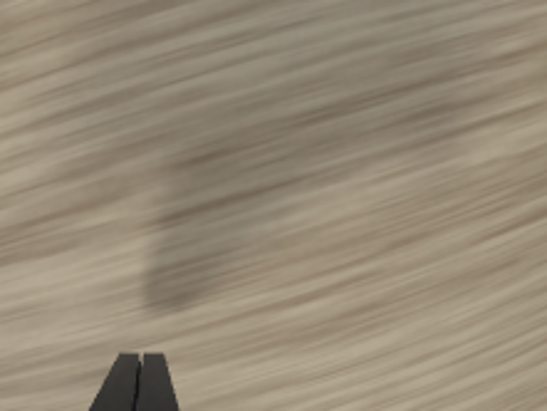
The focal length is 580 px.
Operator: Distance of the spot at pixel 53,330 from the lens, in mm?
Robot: 145
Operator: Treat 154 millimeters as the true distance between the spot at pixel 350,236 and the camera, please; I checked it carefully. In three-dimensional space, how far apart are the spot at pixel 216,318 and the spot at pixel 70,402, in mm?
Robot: 48
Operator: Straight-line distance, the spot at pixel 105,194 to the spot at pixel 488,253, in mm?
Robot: 109
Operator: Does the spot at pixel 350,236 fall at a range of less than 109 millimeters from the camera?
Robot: no
